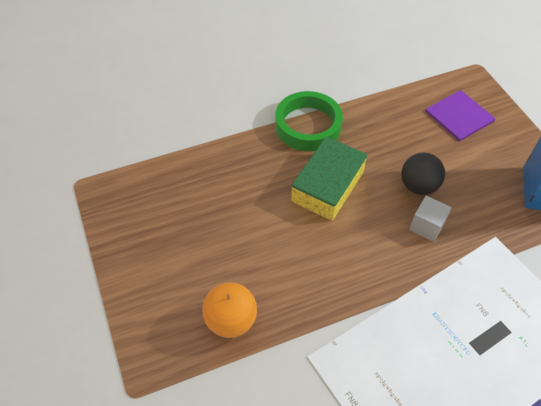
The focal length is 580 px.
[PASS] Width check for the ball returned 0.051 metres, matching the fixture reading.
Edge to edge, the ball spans 0.051 metres.
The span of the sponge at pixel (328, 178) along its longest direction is 0.096 metres.
